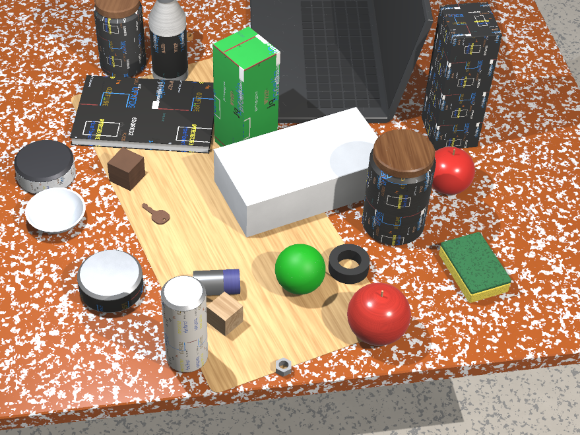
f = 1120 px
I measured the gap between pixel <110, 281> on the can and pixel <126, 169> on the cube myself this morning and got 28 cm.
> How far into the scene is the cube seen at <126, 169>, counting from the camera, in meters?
approximately 2.2 m
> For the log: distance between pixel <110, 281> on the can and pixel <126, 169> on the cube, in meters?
0.28 m
